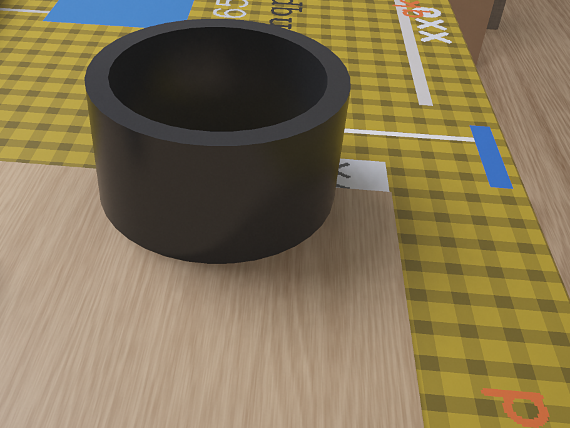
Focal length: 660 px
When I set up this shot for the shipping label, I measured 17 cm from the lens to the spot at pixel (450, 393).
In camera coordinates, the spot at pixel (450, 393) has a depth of 17 cm.
